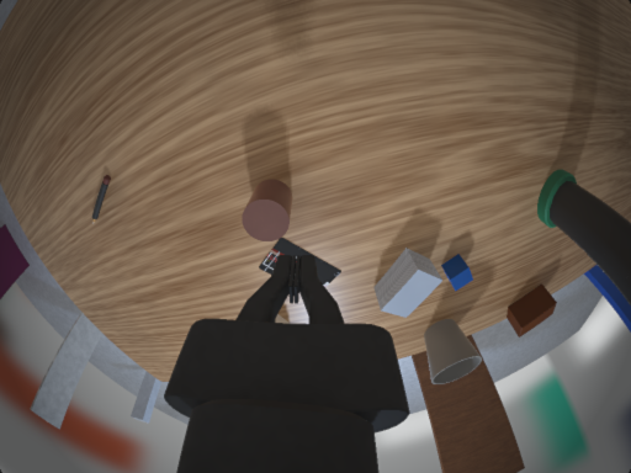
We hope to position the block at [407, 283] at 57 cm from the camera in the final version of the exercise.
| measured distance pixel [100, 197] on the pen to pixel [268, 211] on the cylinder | 22.6 cm |
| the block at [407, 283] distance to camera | 25.3 cm |
